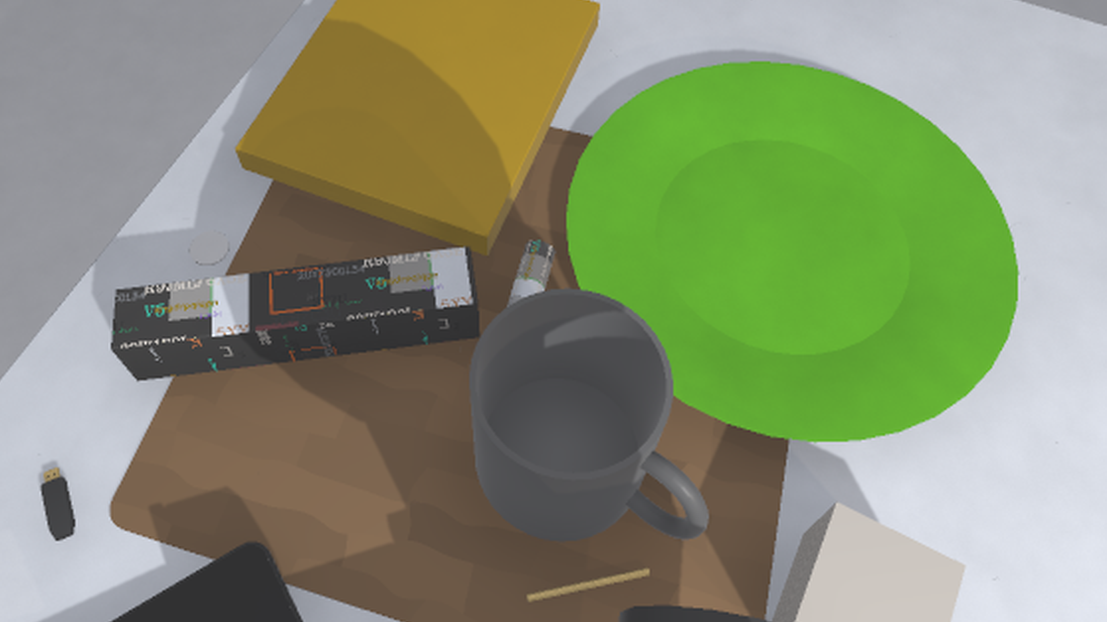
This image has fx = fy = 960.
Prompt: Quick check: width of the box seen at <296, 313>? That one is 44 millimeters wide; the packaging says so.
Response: 44 millimeters

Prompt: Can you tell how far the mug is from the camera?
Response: ~443 millimeters

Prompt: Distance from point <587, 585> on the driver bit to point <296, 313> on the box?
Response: ~173 millimeters

